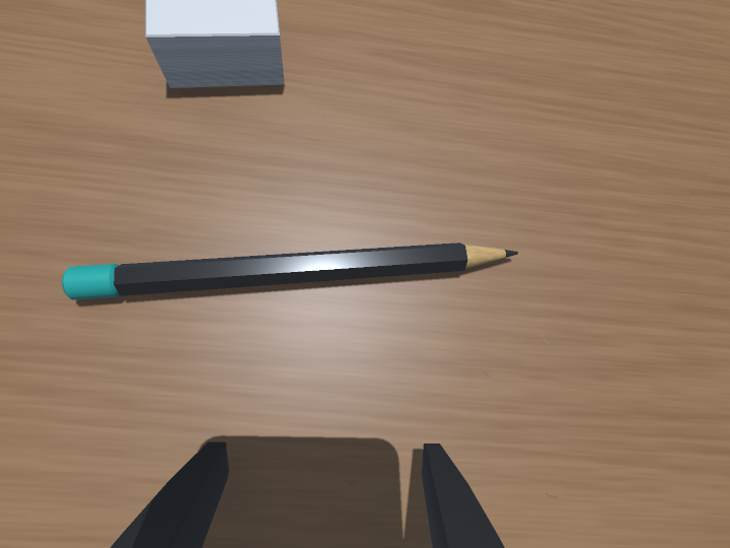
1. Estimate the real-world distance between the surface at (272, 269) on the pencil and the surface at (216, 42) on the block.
2.9 inches.
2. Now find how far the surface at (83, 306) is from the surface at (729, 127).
9.7 inches.
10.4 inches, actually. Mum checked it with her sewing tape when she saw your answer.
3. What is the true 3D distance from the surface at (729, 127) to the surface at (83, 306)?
10.4 inches.
